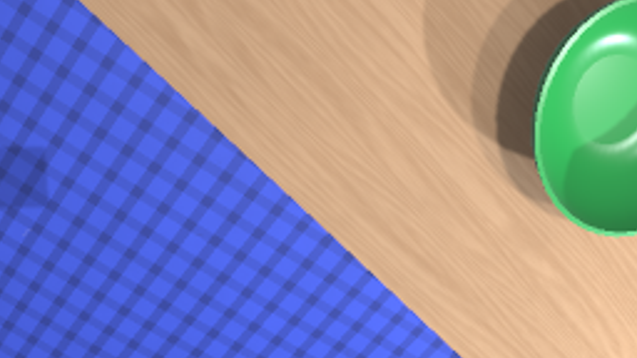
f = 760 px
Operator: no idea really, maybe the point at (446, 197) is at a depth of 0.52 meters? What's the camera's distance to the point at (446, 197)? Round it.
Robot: 0.45 meters or so.
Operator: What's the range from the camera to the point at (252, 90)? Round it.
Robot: Roughly 0.41 meters.
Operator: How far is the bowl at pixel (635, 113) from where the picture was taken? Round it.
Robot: Close to 0.44 meters.
